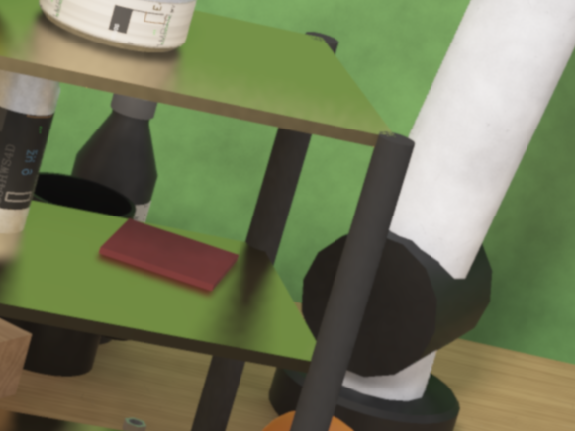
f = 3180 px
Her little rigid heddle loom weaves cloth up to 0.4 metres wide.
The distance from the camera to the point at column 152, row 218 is 2.4 metres.
